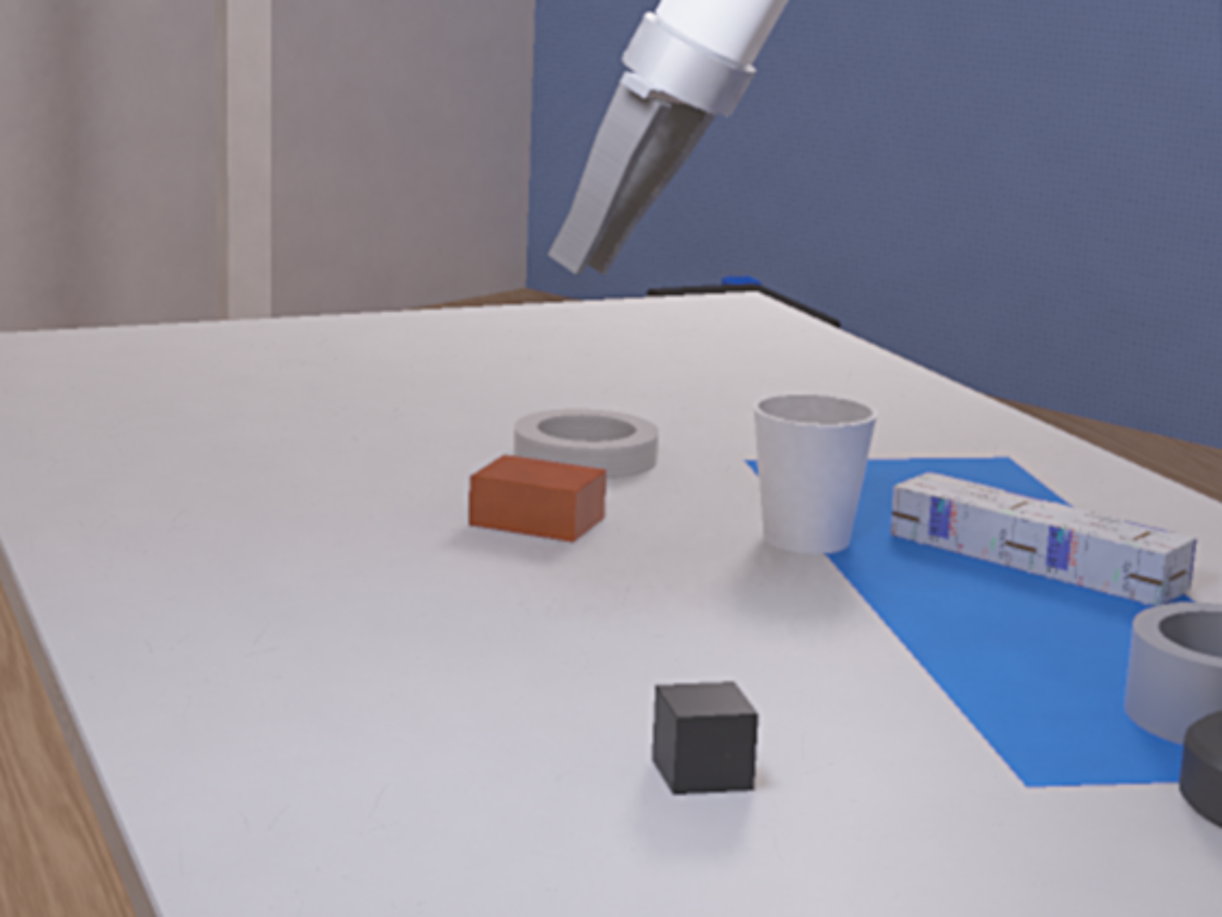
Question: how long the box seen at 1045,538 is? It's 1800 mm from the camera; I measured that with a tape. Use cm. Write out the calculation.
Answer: Depth = 180.0 cm (your figure)
Edge pixels: (893, 502), (1189, 575)
Apparent size = √((1189 - 893)² + (575 - 502)²) = 305 px
Focal length ≈ 2150 px
Physical size = depth × apparent size / focal length = 180.0 × 305 / 2150 = 25.5 cm
